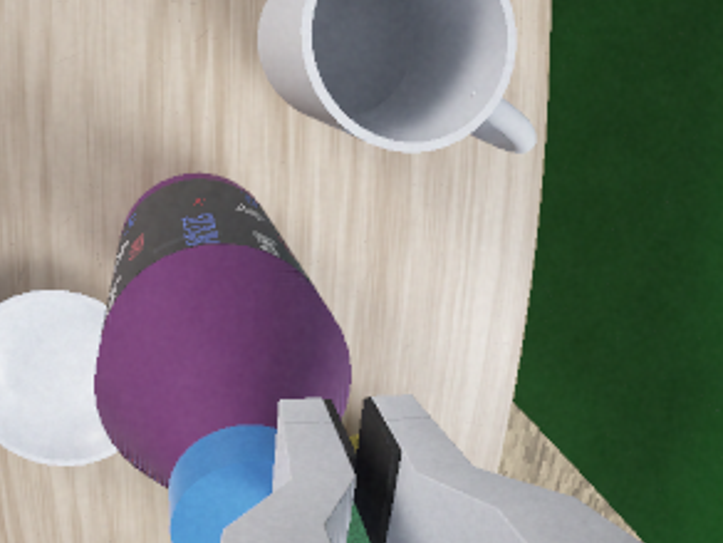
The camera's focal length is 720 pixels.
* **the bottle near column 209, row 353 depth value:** 15.2cm
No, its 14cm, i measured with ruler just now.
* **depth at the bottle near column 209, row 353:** 14cm
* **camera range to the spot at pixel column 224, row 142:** 27cm
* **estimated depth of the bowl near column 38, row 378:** 27.4cm
